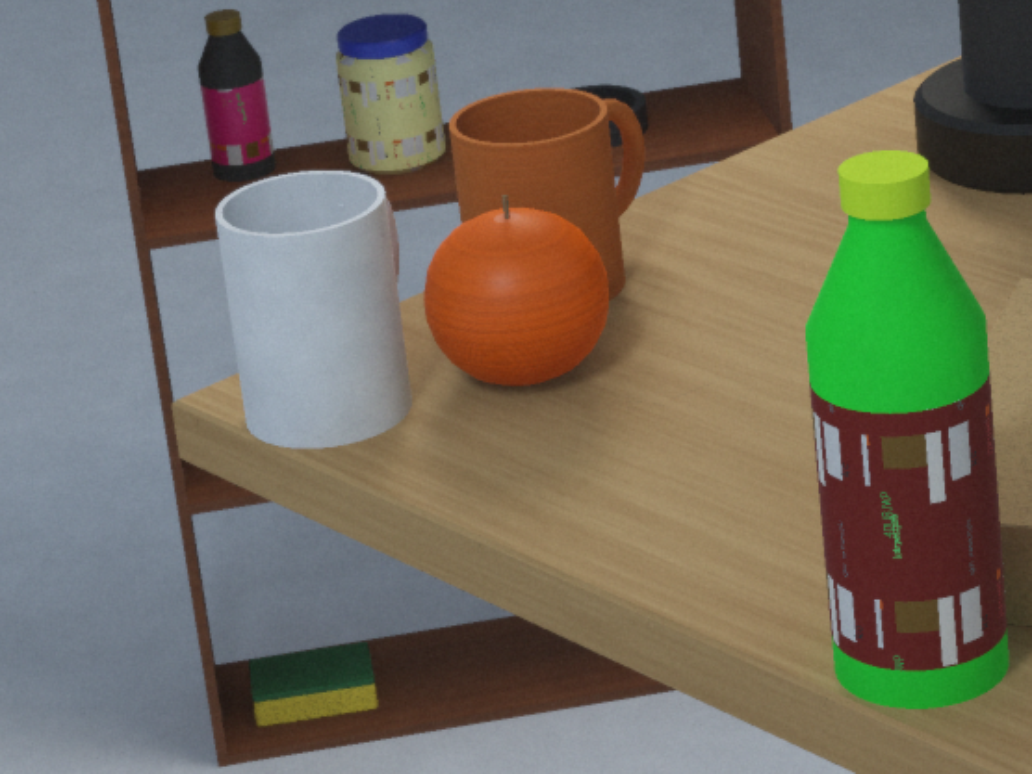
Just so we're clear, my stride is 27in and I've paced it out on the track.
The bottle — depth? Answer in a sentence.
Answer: I'd say 45.4in.
